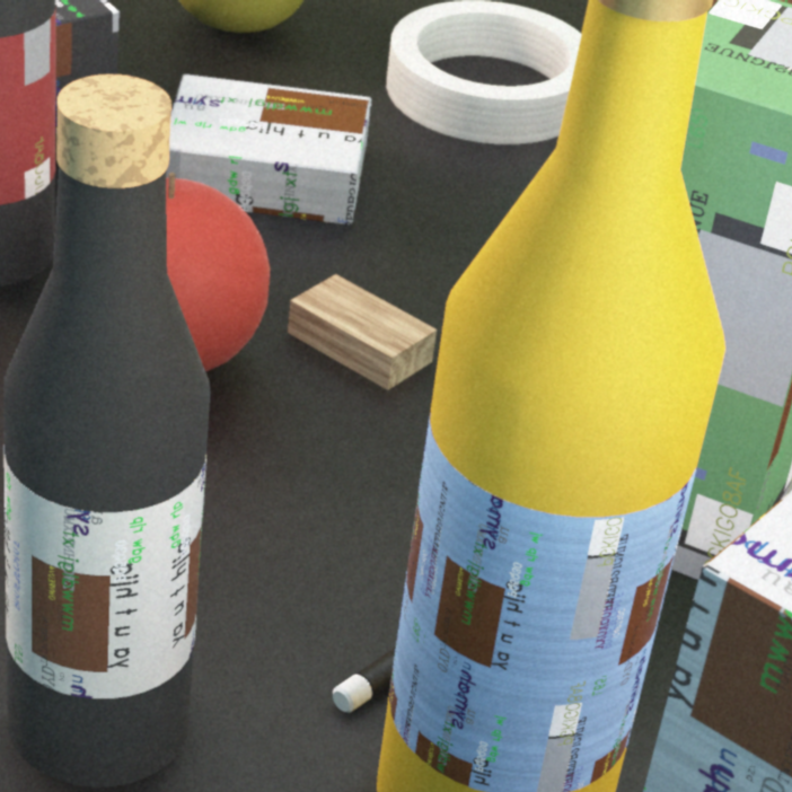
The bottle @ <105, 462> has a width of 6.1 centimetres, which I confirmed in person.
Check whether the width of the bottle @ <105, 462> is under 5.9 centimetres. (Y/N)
N.
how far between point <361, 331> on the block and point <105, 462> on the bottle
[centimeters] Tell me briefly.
It comes to 29.8 centimetres.
